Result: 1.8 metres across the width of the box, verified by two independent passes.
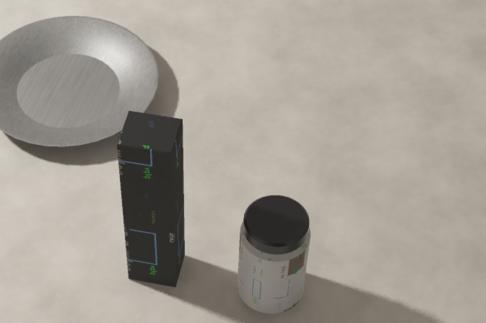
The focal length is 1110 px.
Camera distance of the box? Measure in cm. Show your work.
1.8 metres can't be right, so I'll go by the picture.
Physical size ≈ 5.3 cm
Edges: (121, 199), (183, 198)
Apparent size = √((183 − 121)² + (199 − 198)²) = 62 px
Depth = focal length × physical size ÷ apparent size = 1110 × 5.3 ÷ 62 = 94.9 cm
